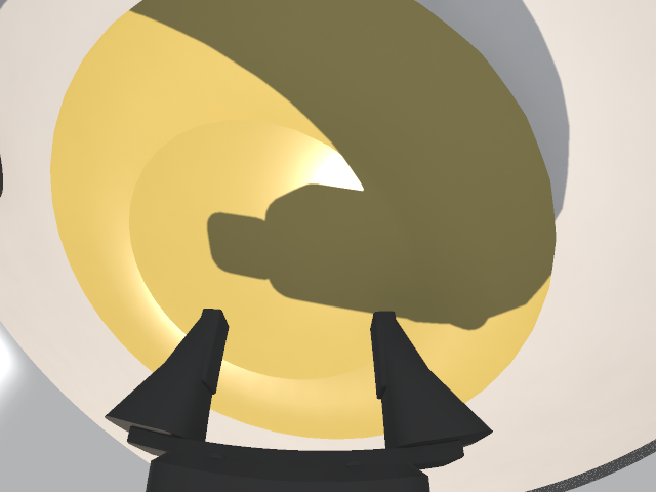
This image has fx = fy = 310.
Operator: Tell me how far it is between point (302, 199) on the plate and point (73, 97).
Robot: 111 mm
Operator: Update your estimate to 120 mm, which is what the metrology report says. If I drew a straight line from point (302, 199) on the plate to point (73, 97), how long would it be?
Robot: 120 mm
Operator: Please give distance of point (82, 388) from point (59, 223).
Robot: 399 mm
